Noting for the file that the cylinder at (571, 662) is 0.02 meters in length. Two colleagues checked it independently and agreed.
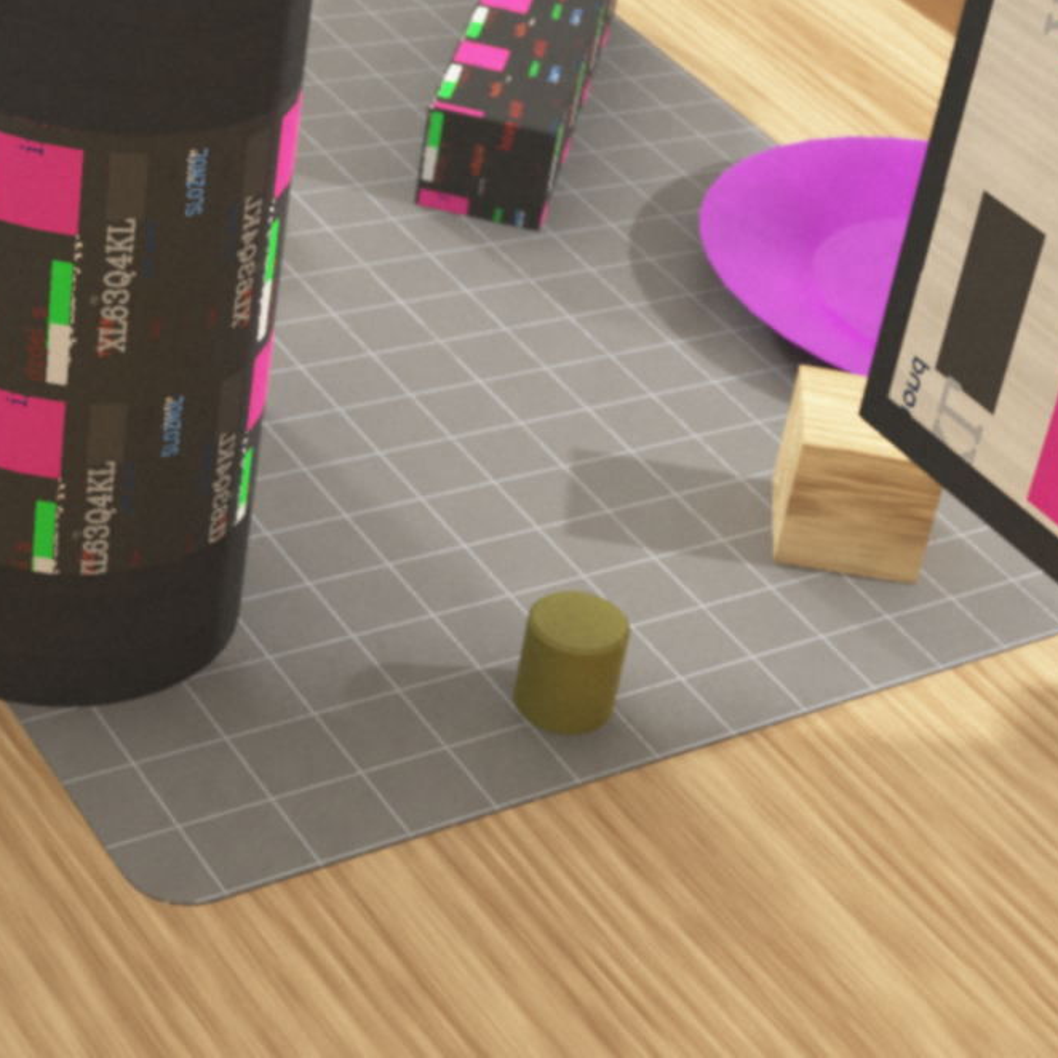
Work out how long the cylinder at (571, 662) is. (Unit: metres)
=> 0.02 meters
